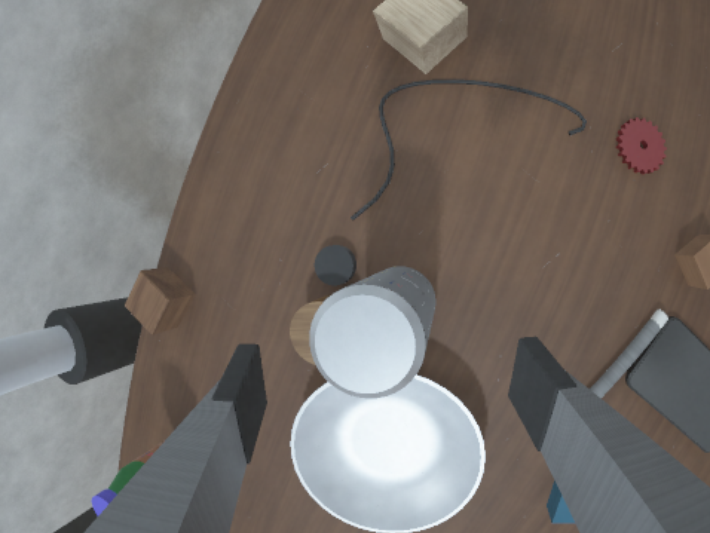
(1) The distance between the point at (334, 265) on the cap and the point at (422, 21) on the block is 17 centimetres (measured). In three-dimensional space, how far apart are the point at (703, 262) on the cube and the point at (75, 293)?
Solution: 75 centimetres
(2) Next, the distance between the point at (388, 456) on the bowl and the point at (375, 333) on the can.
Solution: 17 centimetres
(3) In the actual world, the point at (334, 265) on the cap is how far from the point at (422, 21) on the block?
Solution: 17 centimetres
